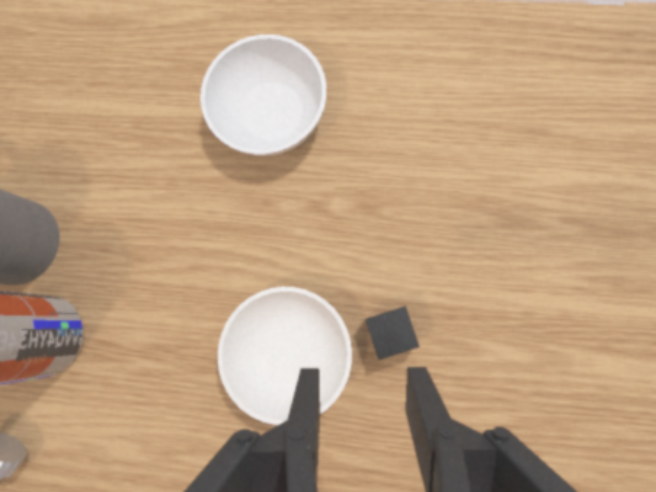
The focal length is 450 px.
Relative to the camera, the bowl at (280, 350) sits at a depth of 35.1 cm.
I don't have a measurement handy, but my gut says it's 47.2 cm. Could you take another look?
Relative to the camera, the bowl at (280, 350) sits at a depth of 35.1 cm.
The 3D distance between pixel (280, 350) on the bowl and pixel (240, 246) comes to 9.1 cm.
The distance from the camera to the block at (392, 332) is 32.1 cm.
